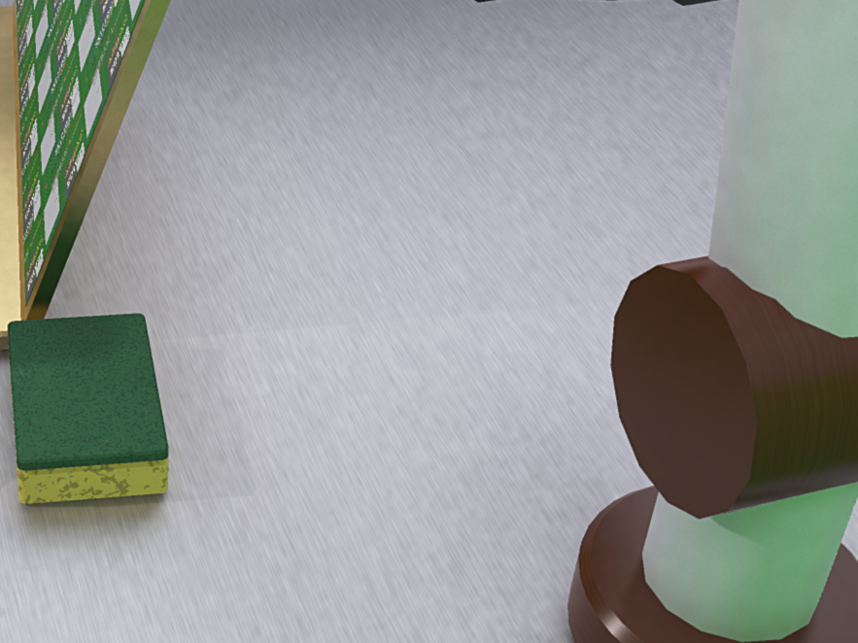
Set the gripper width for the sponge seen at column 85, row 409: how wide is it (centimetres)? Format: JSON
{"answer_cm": 6.4}
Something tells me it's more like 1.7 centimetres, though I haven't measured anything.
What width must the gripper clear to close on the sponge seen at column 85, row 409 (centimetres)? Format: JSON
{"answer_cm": 6.4}
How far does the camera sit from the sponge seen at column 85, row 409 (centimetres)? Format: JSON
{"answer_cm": 70.7}
